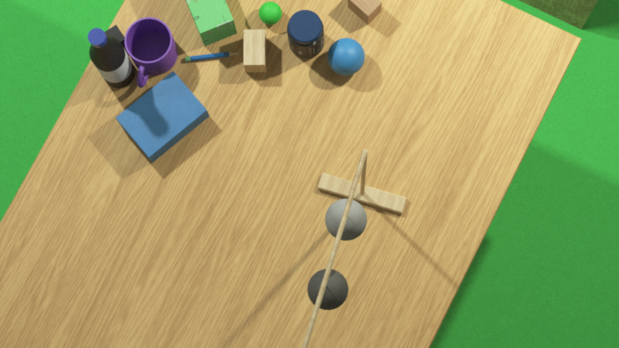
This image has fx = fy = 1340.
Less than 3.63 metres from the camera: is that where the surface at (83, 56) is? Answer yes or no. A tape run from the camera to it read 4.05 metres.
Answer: No.
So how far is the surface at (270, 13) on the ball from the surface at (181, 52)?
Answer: 0.22 metres.
